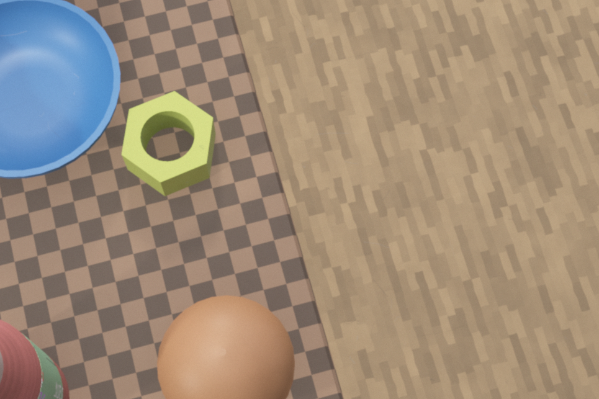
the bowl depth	53 cm
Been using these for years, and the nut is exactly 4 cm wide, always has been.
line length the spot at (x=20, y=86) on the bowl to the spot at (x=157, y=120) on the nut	7 cm
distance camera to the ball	40 cm
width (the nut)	4 cm
